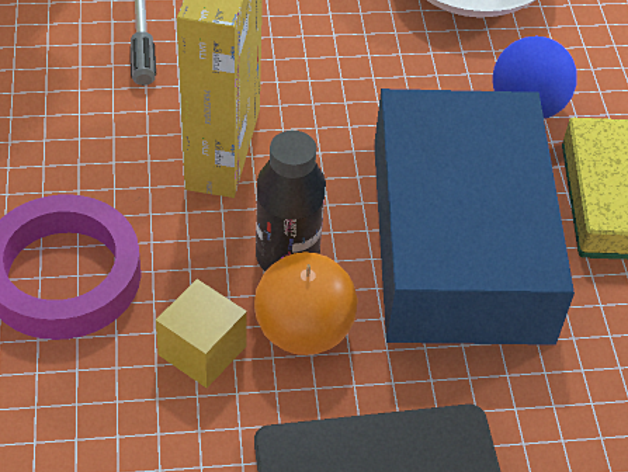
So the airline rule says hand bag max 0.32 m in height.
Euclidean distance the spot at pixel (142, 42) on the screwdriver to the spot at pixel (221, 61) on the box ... 0.2 m
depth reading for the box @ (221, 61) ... 0.82 m
